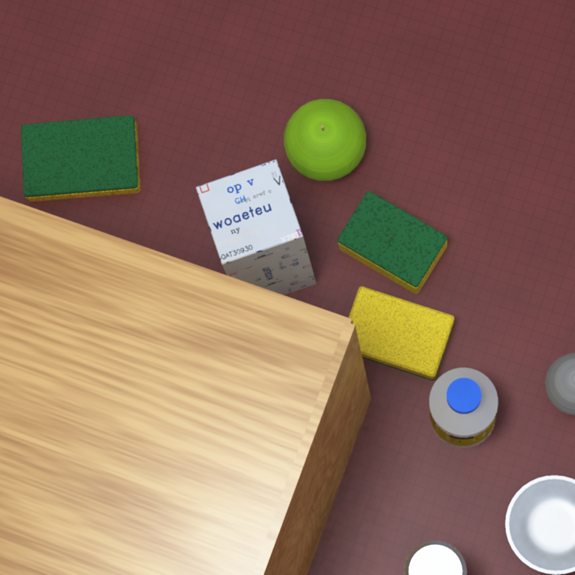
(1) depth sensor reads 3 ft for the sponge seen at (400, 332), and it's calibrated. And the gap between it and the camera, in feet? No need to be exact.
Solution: 3 ft.
